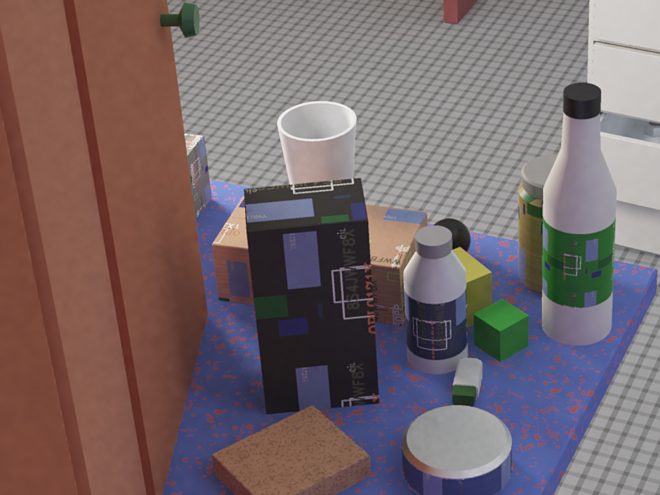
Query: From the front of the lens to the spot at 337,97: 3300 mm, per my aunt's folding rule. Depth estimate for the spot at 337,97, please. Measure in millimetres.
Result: 3300
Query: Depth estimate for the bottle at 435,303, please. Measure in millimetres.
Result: 1221
